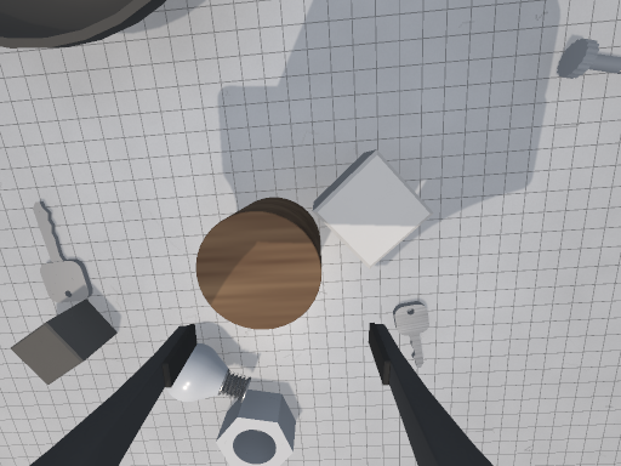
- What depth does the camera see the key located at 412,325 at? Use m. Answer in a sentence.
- The range from the camera to the key located at 412,325 is 0.158m.
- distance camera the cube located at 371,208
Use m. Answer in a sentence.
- Measured from the camera, the cube located at 371,208 is 0.112m away.
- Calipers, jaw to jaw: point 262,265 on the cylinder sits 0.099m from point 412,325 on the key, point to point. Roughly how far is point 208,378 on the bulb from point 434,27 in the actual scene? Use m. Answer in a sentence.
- Measured point to point, point 208,378 on the bulb and point 434,27 are 0.201m apart.
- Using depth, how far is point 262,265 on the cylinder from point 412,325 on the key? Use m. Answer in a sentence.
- Measured in 3D, the distance from point 262,265 on the cylinder to point 412,325 on the key is 0.099m.
